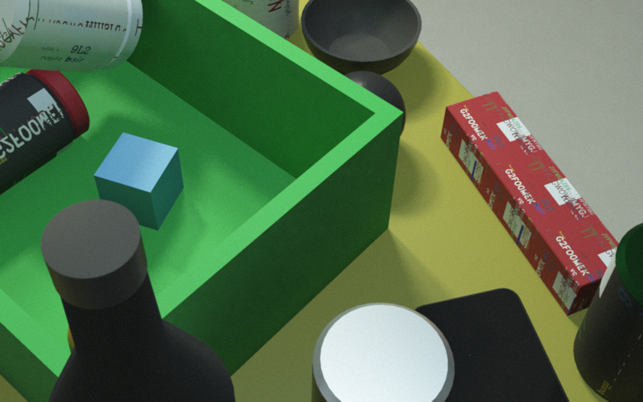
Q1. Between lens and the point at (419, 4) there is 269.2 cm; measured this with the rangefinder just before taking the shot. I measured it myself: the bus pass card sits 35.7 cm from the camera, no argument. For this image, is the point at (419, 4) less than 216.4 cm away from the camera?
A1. no

